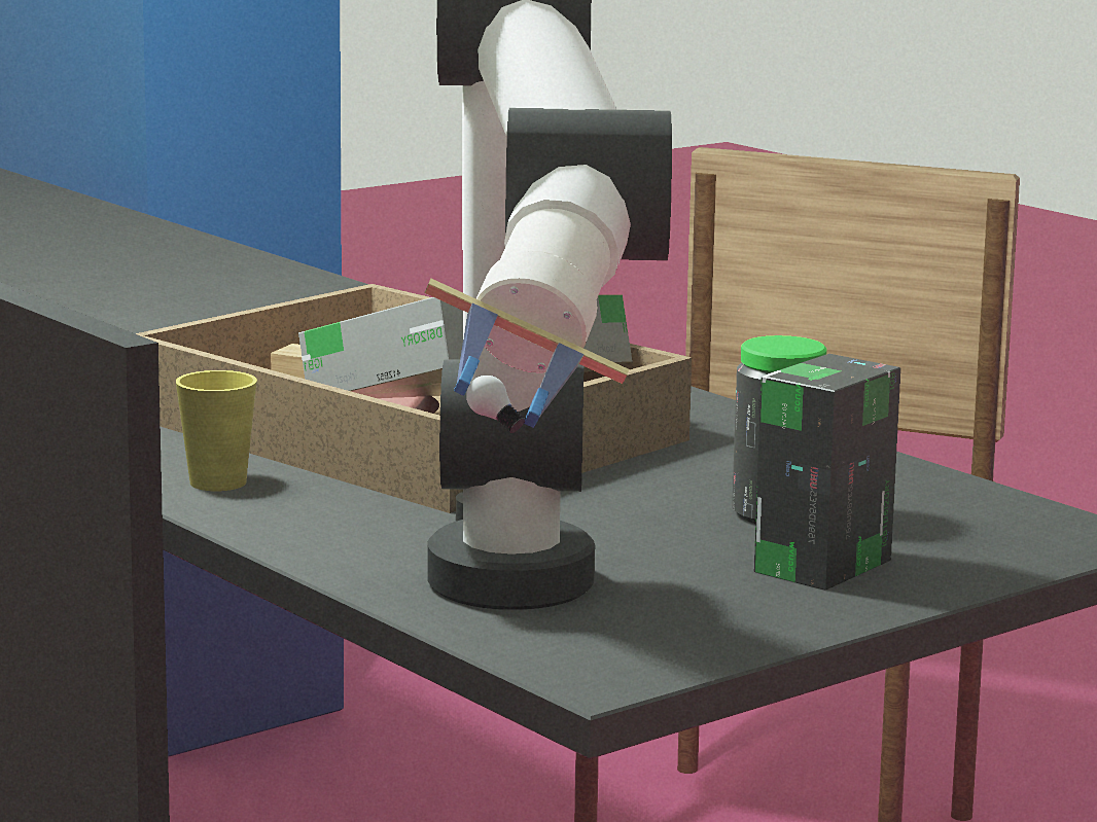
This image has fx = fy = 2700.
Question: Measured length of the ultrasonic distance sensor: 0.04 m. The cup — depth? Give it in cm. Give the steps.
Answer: Actual span ≈ 10.3 cm
Edges: (216, 370), (216, 490)
Span in pixels = 490 − 370 = 120 px
Distance = focal length × actual span / span in pixels = 2700 × 10.3 / 120 = 231.8 cm
